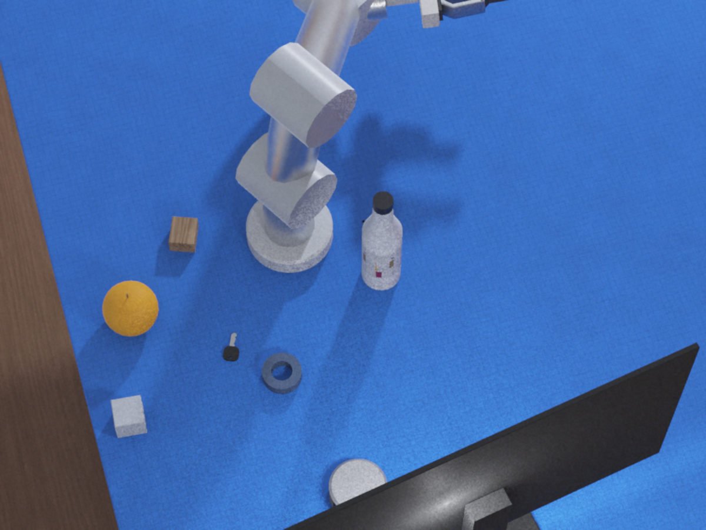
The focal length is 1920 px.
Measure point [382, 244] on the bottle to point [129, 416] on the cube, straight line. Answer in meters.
A string stretched from point [382, 244] on the bottle to point [129, 416] on the cube would measure 0.45 m.
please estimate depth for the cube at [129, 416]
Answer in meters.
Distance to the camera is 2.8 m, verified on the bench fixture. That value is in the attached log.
Relative to the camera, the cube at [129, 416] sits at a depth of 2.8 m.
